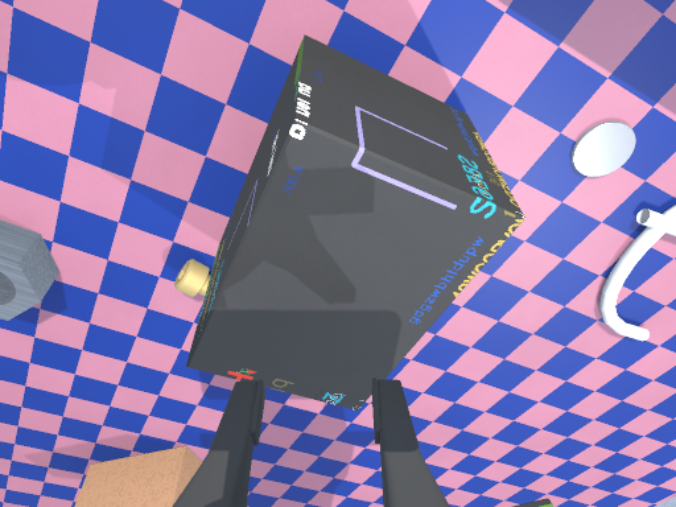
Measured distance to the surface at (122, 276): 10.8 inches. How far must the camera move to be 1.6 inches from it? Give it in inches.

9.2

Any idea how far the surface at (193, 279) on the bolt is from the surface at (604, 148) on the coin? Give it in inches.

8.4

